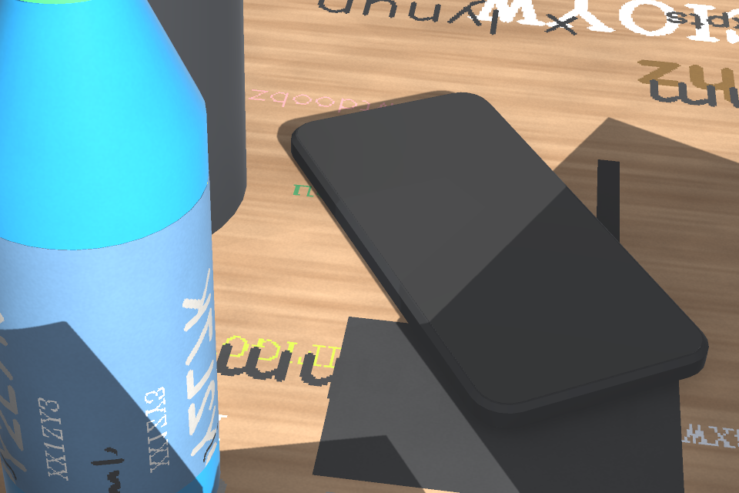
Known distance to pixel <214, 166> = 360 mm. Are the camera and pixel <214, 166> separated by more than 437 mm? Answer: Nope
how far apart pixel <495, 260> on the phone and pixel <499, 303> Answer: Taking depth into account, pixel <495, 260> on the phone and pixel <499, 303> are 16 mm apart.
